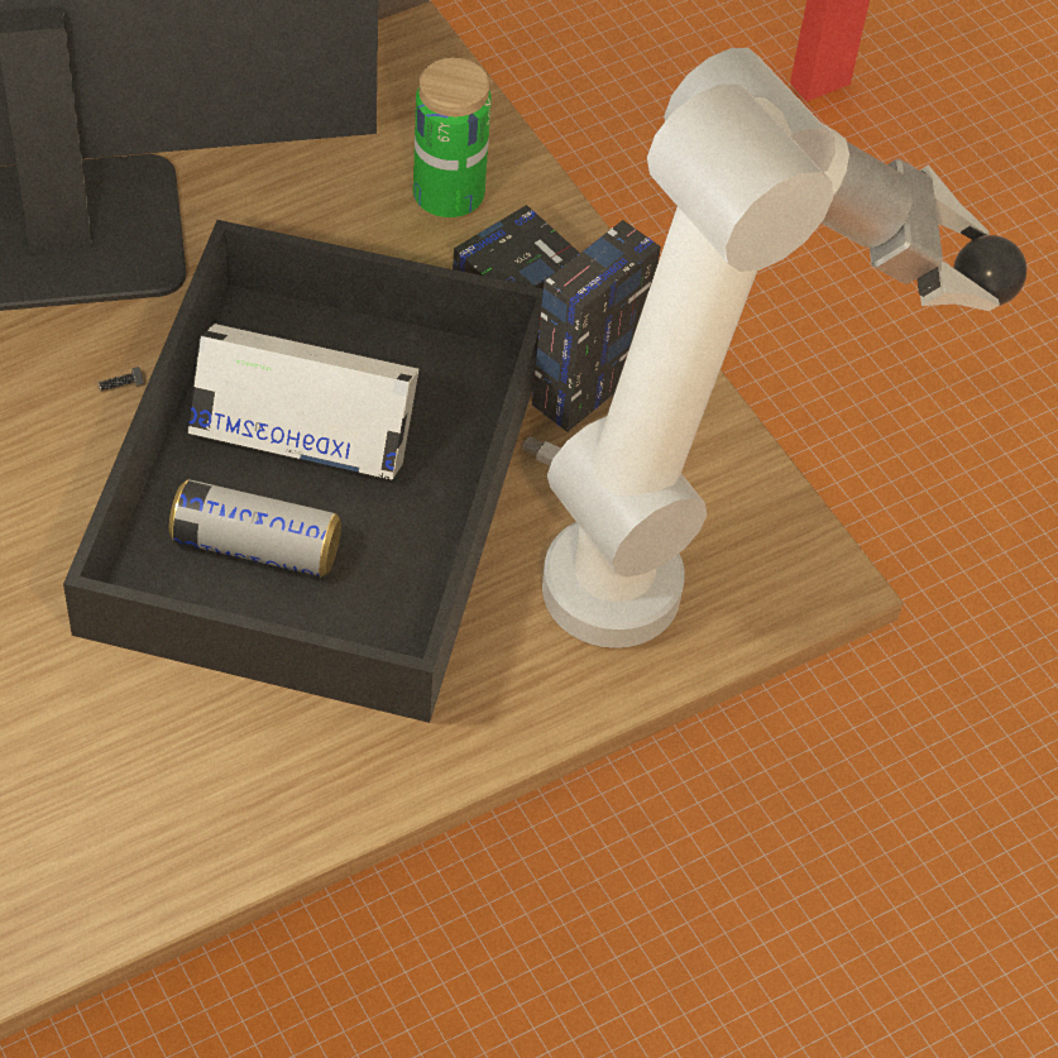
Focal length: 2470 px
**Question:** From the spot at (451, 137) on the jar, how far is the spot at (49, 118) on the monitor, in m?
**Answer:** 0.35 metres

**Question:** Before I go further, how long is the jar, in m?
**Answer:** 0.15 metres

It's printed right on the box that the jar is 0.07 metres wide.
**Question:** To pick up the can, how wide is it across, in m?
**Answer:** 0.06 metres

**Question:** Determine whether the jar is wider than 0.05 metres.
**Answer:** yep

